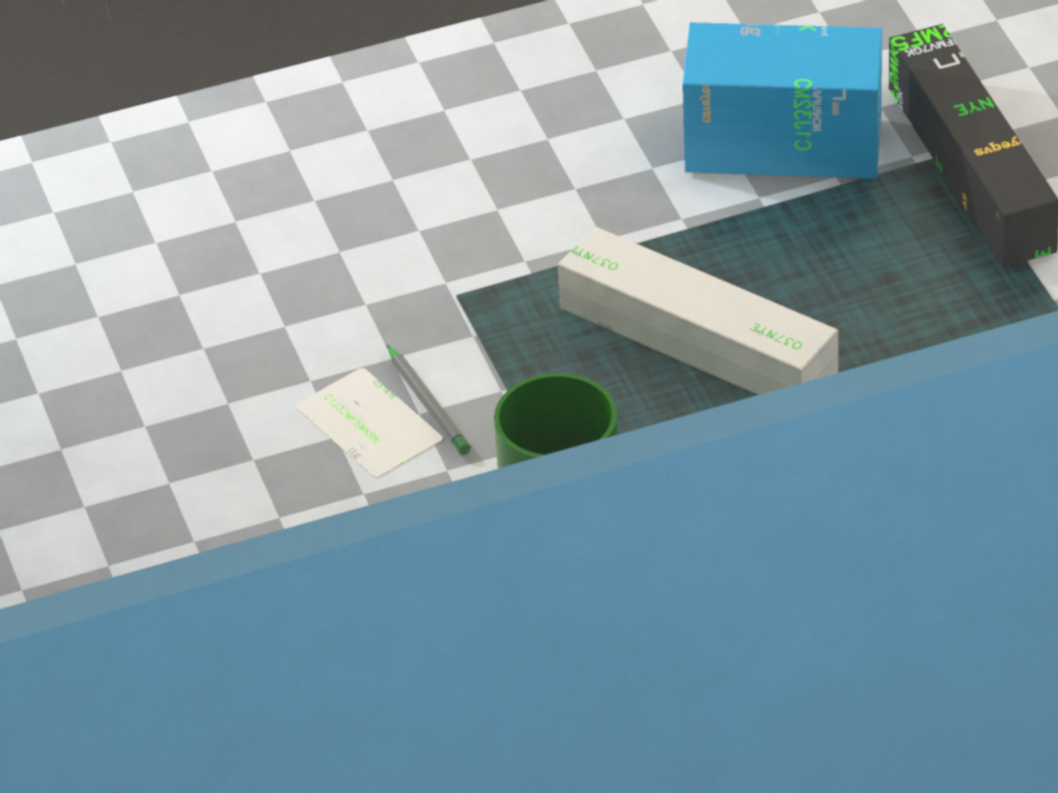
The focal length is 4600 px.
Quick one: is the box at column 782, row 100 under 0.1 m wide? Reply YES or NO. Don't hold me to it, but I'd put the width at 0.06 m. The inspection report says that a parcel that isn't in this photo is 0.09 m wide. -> NO
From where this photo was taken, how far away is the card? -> 2.89 m
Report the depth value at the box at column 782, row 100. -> 3 m
